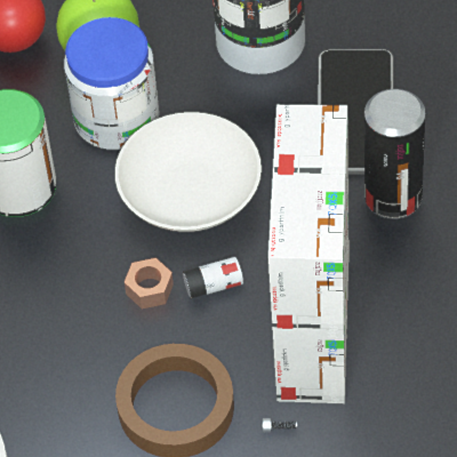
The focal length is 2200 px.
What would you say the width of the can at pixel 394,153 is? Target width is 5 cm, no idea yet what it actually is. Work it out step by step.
Distance ~ 196.8 cm
Edges: (365, 154), (423, 154)
Size in the image = 423 - 365 = 58 px
Real size = distance * size in the image / focal length = 196.8 * 58 / 2200 = 5.2 cm
